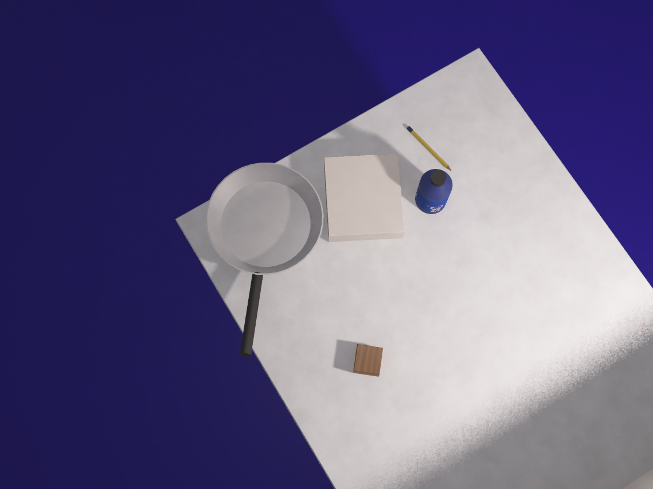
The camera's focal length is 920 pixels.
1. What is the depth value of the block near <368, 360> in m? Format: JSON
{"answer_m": 1.81}
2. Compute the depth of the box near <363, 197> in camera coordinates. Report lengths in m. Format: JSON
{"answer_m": 1.88}
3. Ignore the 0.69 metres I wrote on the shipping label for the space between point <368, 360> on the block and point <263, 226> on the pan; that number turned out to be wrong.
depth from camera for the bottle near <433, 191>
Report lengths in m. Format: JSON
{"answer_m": 1.82}
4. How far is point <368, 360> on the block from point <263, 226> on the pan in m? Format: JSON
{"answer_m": 0.35}
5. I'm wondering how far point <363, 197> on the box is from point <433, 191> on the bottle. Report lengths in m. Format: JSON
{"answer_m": 0.15}
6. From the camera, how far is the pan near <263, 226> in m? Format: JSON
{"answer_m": 1.91}
